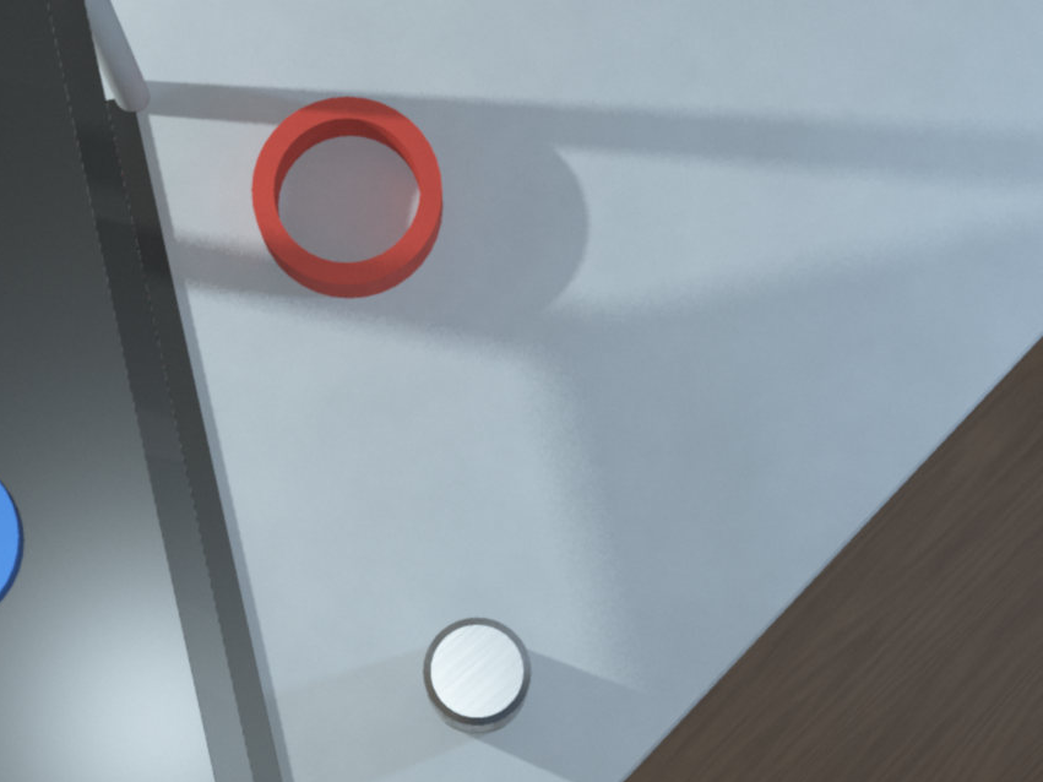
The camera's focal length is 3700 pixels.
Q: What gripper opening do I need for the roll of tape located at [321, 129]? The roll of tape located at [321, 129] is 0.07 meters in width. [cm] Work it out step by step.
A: Physical span ≈ 7.0 cm (given)
There's nothing to calculate: the width is 7.0 cm.
